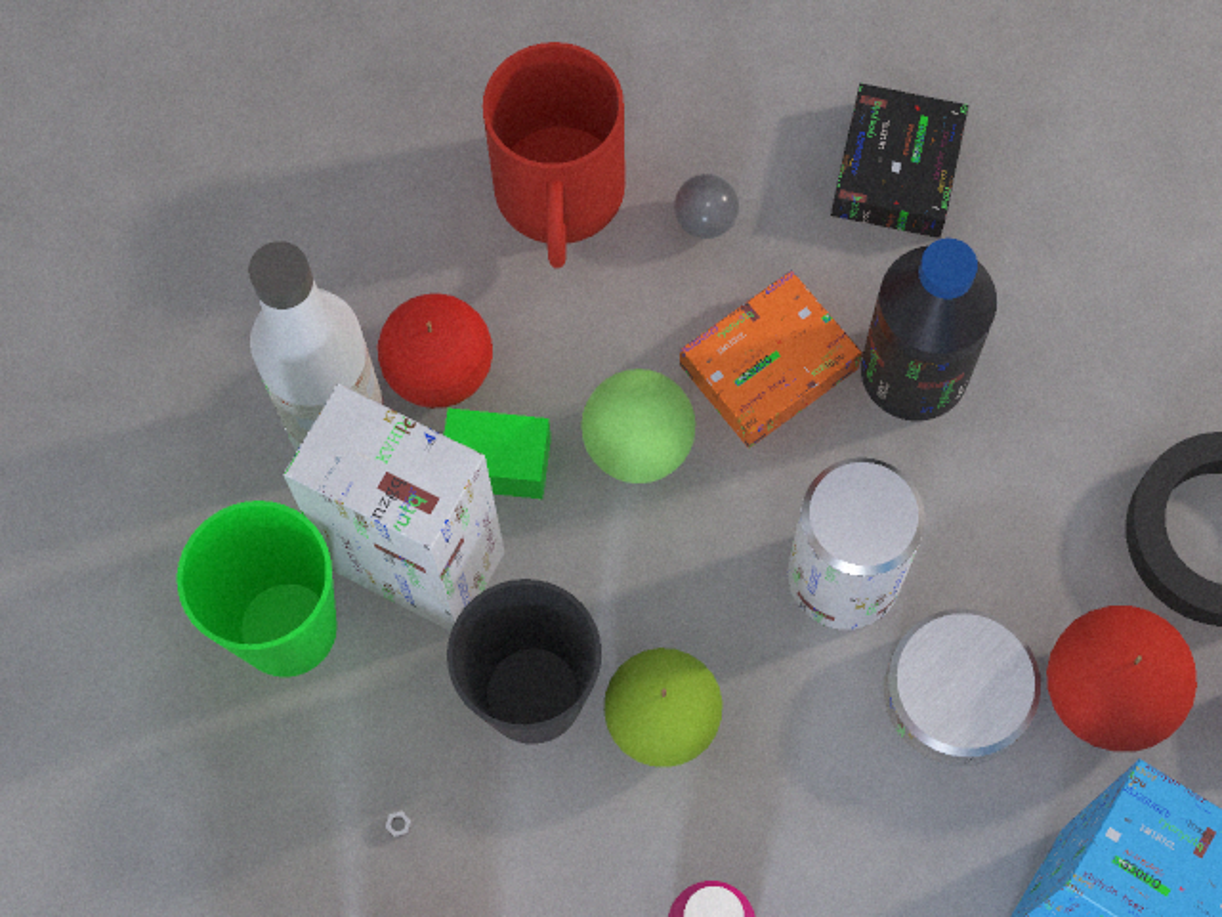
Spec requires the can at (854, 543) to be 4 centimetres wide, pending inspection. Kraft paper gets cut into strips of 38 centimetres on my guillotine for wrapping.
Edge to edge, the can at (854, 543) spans 6 centimetres.
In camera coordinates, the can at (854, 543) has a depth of 115 centimetres.
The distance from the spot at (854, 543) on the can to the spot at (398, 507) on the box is 24 centimetres.
